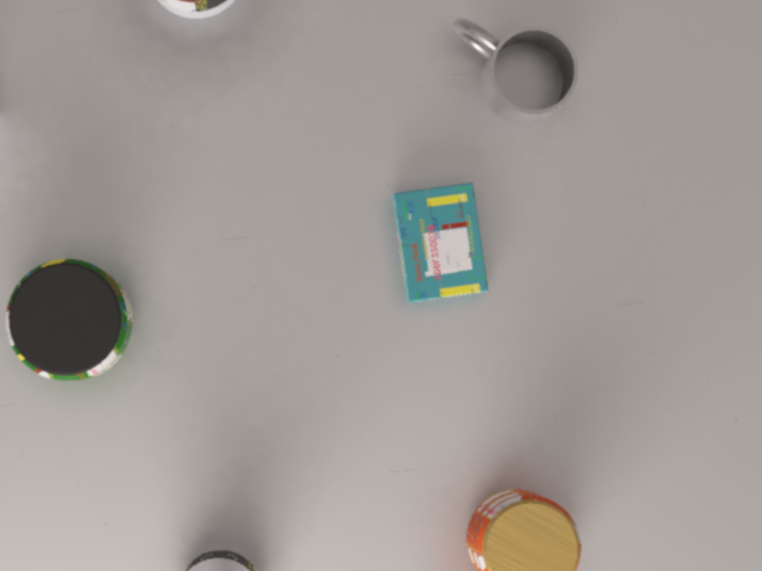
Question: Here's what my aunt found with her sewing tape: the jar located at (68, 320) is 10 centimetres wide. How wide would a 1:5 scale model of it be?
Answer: Going by the figure you gave, it's 2 centimetres.

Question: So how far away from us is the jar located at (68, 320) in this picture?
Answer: 222 centimetres.

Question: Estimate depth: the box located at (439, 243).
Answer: That's 230 centimetres.

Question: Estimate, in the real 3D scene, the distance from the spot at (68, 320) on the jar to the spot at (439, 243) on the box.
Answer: 32 centimetres

